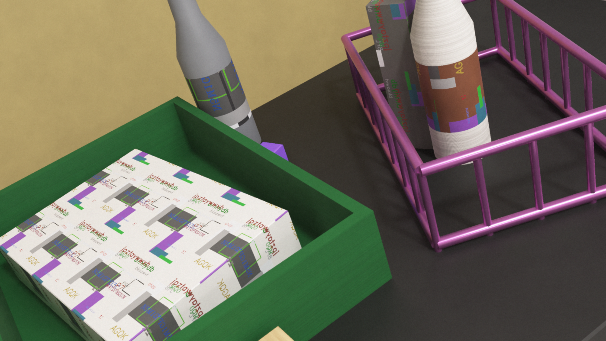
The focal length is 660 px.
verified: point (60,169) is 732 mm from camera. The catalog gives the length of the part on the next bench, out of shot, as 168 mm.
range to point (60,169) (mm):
732
